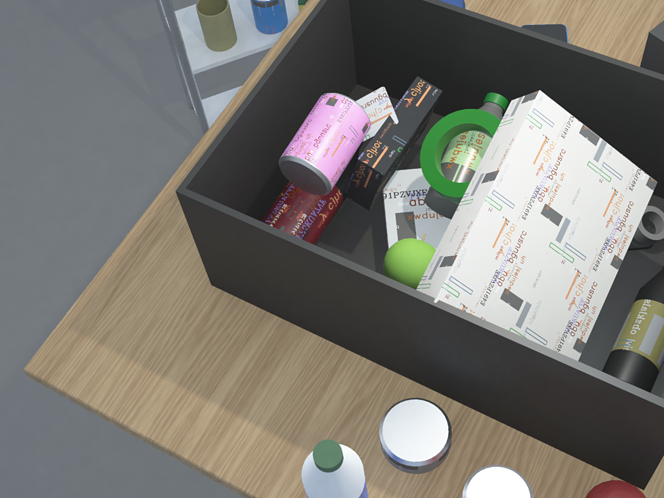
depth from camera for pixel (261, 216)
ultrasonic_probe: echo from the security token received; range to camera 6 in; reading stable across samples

53.7 in

